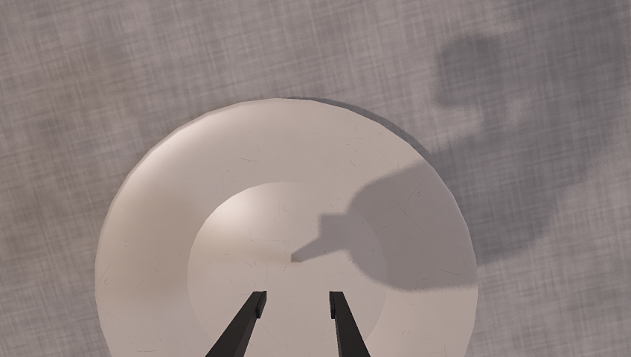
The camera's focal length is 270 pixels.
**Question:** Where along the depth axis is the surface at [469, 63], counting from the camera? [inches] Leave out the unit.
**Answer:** 7.1

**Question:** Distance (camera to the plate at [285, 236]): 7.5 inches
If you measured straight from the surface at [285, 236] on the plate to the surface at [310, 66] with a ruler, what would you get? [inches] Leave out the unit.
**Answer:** 4.7

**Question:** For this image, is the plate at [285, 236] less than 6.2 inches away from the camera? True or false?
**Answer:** False.

